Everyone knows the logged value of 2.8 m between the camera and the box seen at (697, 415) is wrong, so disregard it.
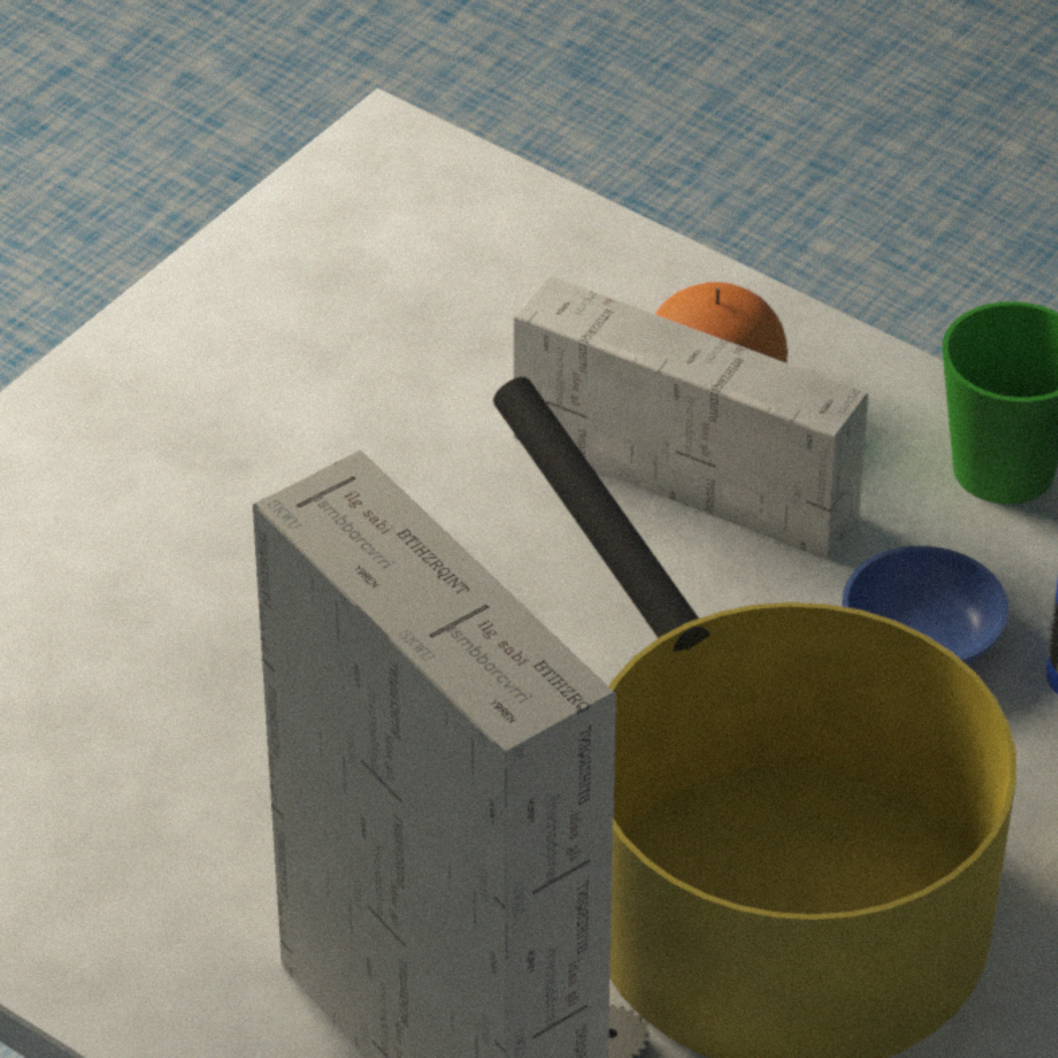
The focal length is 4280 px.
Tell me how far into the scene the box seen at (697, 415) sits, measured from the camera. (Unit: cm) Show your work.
Actual size ~ 19.7 cm
Edges: (513, 351), (860, 481)
Size in pixels = sqrt((860 - 513)**2 + (481 - 351)**2) = 371 px
Distance = focal length * actual size / size in pixels = 4280 * 19.7 / 371 = 227.3 cm
